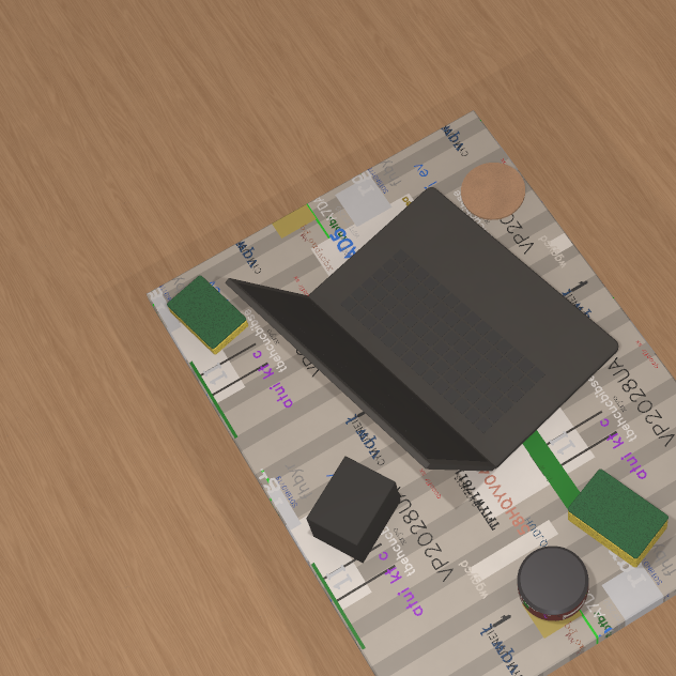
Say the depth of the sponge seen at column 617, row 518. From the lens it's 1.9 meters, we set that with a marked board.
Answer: It's 1.9 meters away.
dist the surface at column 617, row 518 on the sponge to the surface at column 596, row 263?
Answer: I get 0.8 meters.
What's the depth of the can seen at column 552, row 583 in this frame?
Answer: The camera is 1.9 meters from the can seen at column 552, row 583.
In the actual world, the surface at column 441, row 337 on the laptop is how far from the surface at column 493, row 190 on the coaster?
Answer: It comes to 0.2 meters.
